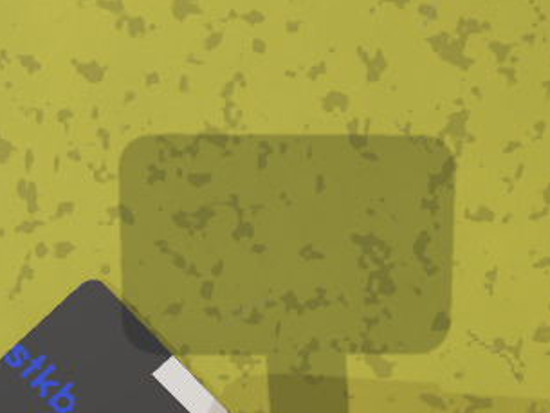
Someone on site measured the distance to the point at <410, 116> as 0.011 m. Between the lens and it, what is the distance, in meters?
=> About 0.159 m, going by the photo. Is 0.011 m a typo?
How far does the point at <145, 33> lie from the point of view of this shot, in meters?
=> 0.149 m
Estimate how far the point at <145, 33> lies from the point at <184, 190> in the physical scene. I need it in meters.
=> 0.03 m
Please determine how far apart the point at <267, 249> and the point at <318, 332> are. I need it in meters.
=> 0.02 m
